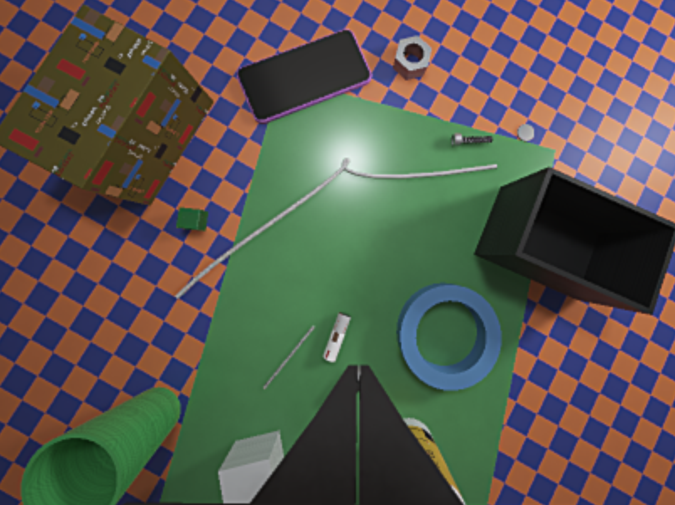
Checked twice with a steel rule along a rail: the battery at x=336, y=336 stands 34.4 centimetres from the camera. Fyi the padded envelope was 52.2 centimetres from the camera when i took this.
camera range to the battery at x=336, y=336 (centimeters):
34.4
